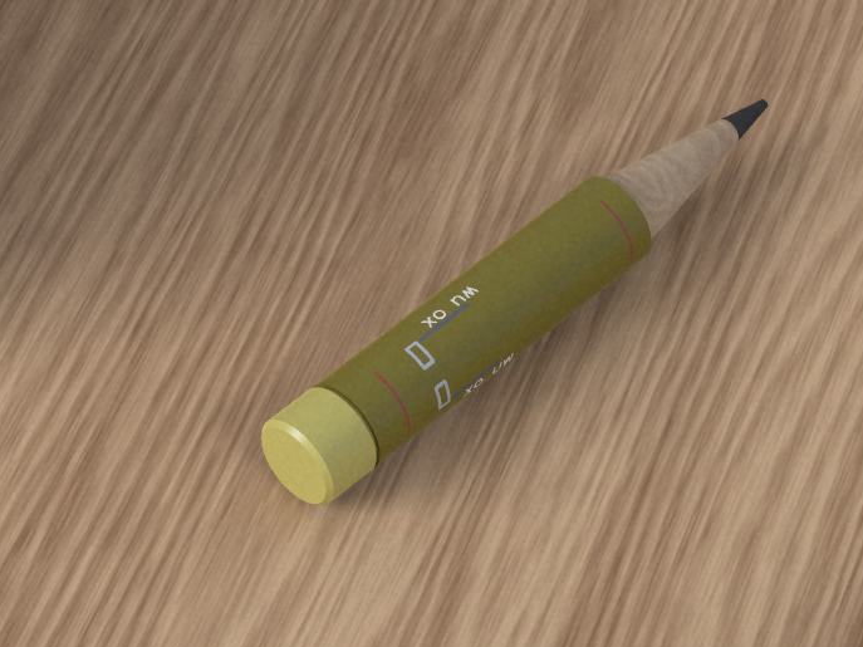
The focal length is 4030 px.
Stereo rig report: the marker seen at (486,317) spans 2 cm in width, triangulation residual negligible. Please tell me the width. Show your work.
Real size: about 2.0 cm, as given
There's nothing to calculate: the width is 2.0 cm.
